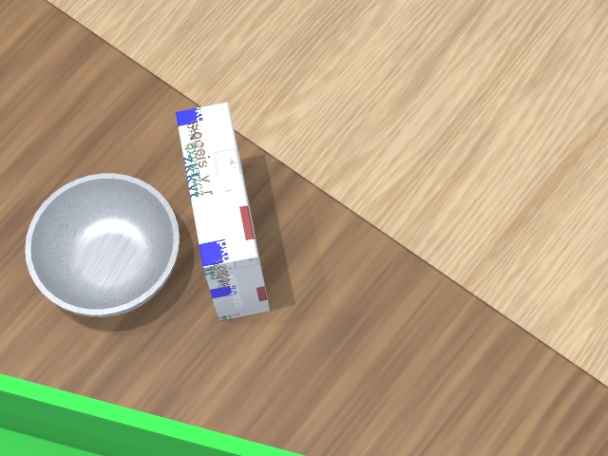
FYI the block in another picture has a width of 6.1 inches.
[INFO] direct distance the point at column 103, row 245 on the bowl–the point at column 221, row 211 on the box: 4 inches
